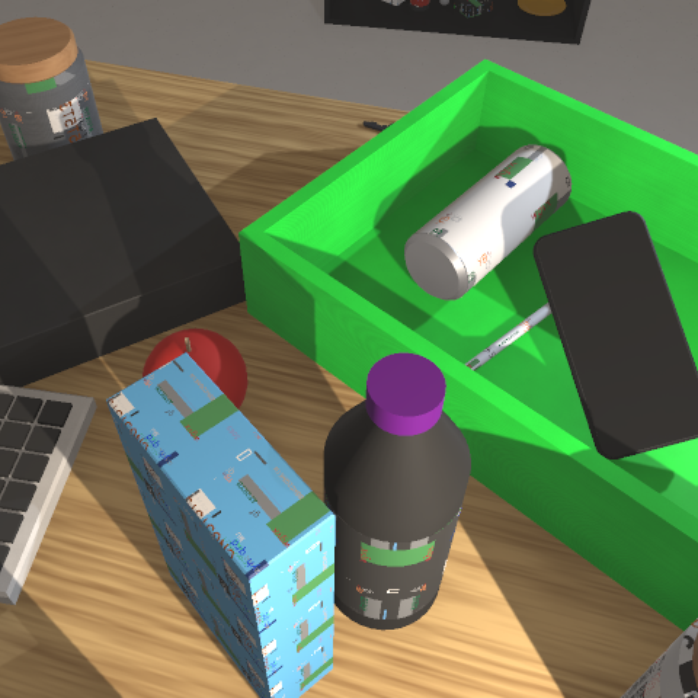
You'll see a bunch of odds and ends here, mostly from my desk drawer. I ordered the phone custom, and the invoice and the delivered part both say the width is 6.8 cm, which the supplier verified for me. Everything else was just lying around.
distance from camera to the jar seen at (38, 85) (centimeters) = 58.9
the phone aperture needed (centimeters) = 6.8
